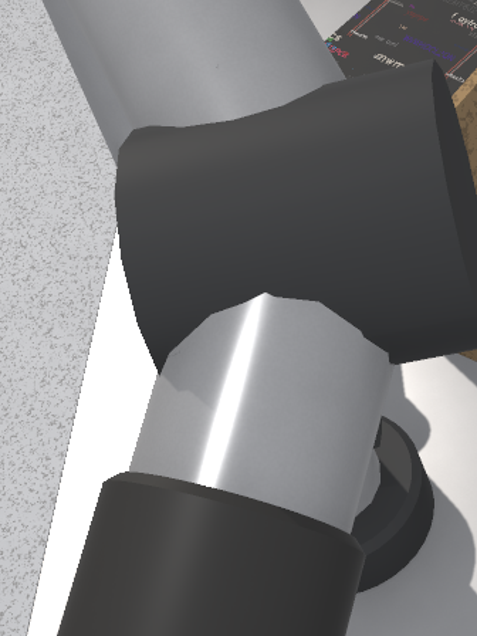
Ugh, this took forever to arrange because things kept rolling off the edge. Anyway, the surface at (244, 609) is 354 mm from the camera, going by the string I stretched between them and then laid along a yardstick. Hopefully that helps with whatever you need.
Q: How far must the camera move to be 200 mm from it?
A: 154 mm
